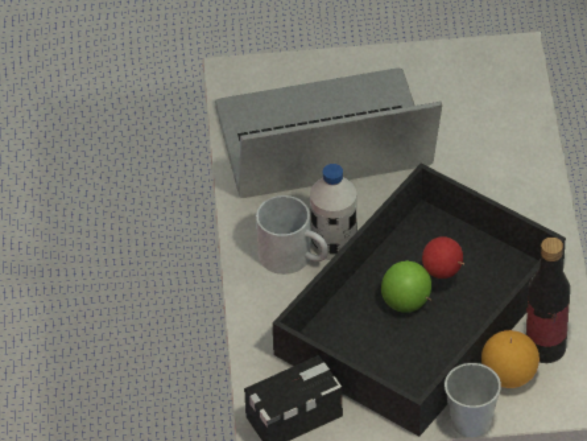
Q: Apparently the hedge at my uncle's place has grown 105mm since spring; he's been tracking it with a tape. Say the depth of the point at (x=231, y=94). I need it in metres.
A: 4.66
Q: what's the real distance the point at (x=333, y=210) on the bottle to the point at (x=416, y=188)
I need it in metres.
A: 0.18
